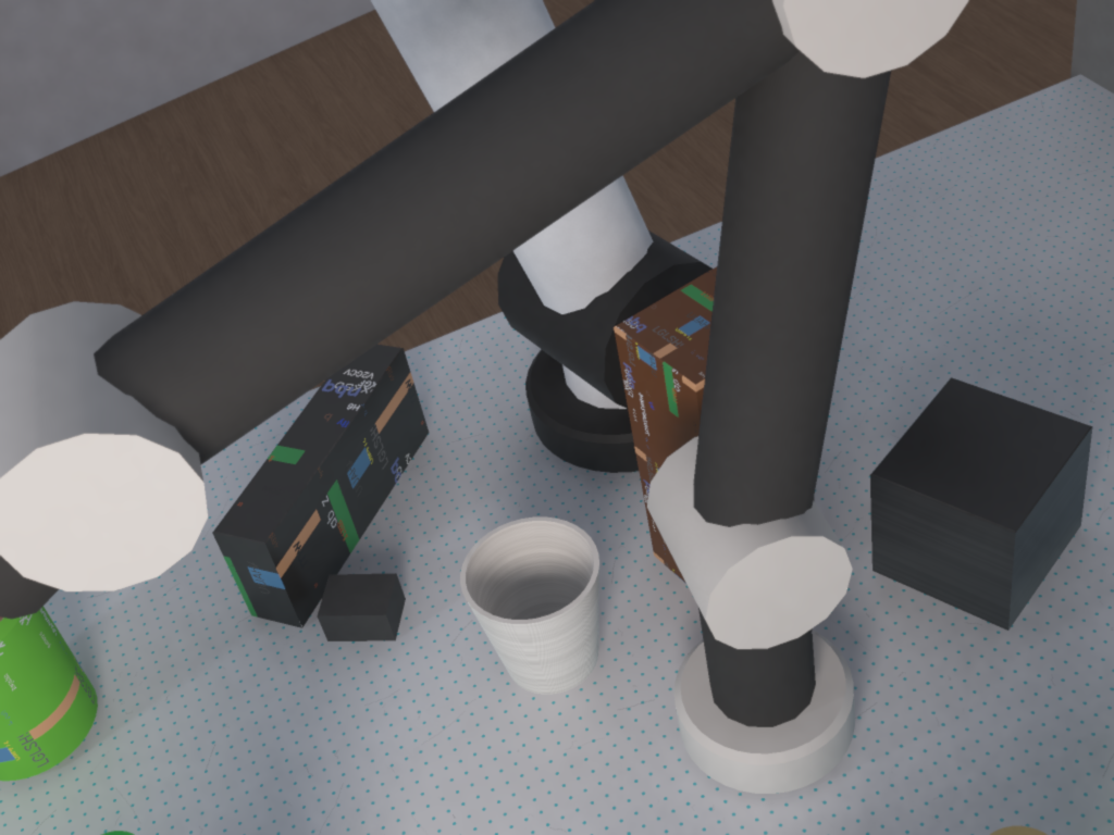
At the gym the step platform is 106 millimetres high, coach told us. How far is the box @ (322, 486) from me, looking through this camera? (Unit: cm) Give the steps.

True size: about 19.4 cm
Endpoints: (244, 599), (404, 353)
Size in the image = sqrt((404 - 244)^2 + (599 - 353)^2) = 293 px
Focal length: about 1450 px
Distance = focal length * true size / size in the image = 1450 * 19.4 / 293 = 96.0 cm
